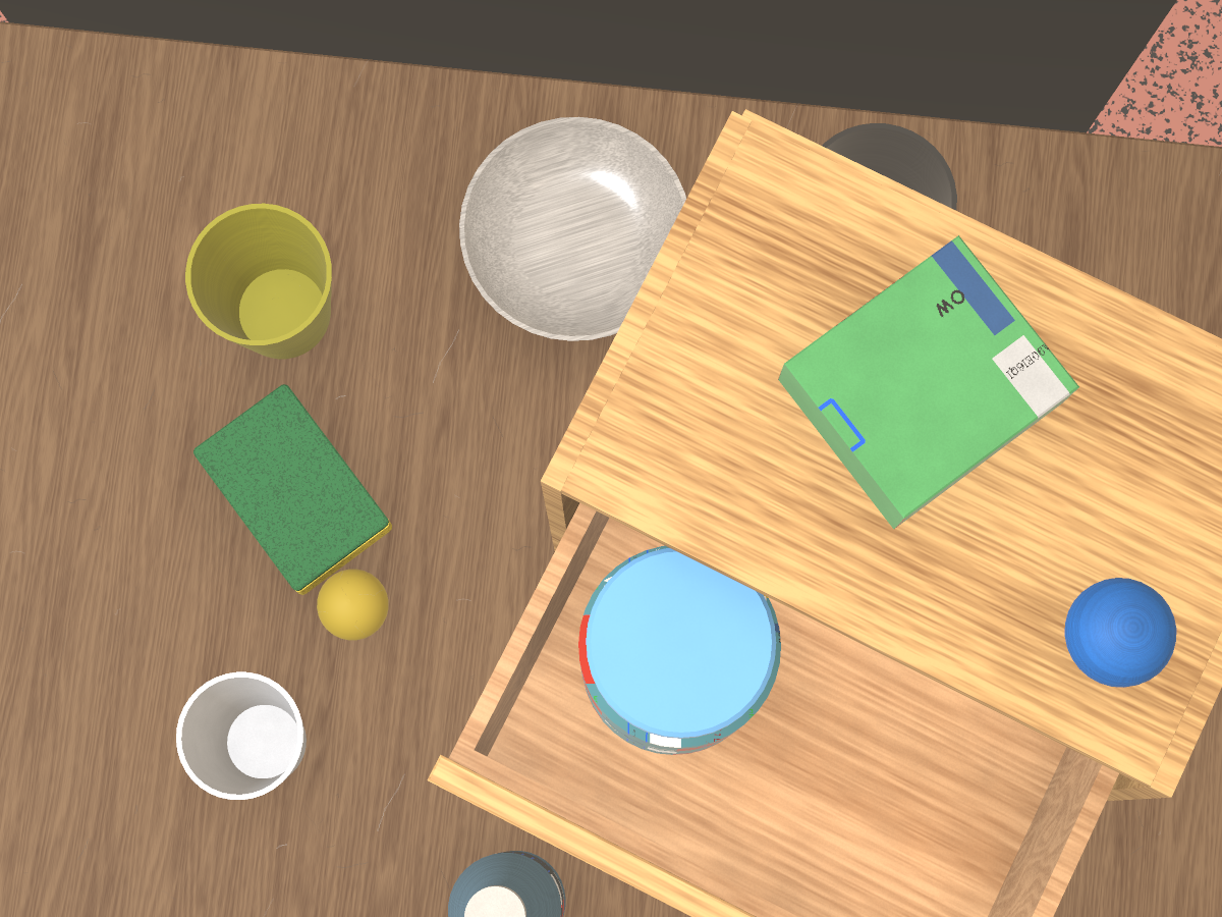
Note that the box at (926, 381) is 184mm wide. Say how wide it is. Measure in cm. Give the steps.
Actual size = 18.4 cm (as stated)
So the width is 18.4 cm.
